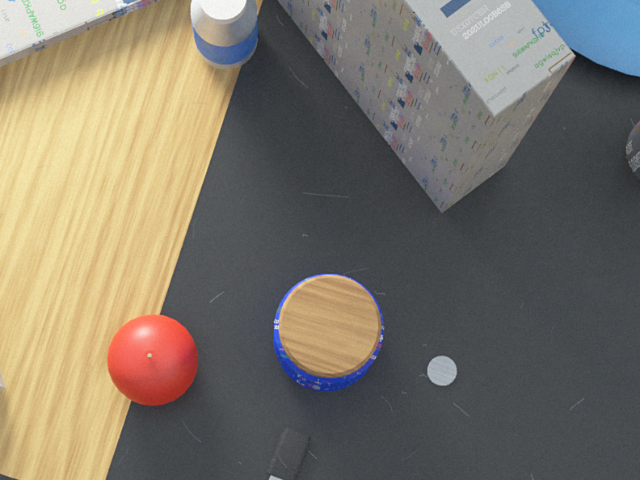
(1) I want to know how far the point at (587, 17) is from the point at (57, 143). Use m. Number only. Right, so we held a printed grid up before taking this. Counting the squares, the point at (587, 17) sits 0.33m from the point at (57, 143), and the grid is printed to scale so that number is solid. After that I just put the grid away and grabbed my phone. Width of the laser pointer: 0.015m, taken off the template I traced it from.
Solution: 0.33
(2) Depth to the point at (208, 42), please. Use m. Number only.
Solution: 1.25
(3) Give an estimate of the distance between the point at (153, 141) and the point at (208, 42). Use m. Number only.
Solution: 0.09
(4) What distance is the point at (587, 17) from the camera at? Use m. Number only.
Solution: 1.31
